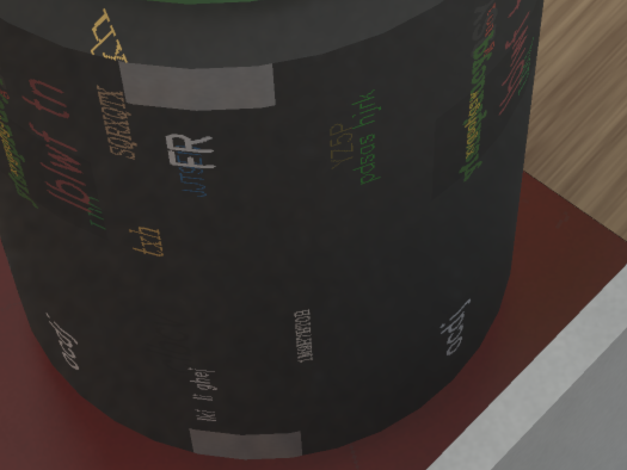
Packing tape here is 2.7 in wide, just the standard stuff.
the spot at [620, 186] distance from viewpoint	12.4 in
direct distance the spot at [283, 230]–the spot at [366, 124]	0.8 in
